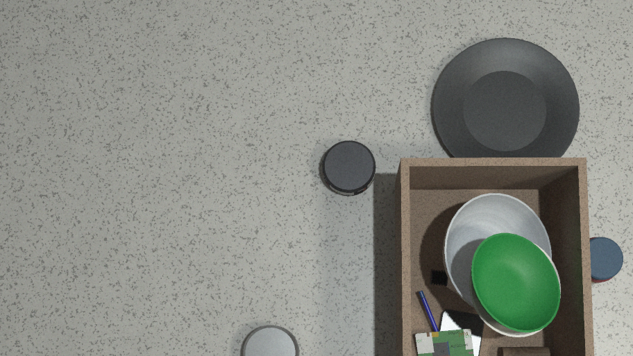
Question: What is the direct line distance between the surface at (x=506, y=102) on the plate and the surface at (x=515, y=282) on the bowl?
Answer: 32.8 centimeters

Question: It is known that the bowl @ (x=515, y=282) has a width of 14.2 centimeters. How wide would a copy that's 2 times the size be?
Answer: 28.4 centimeters

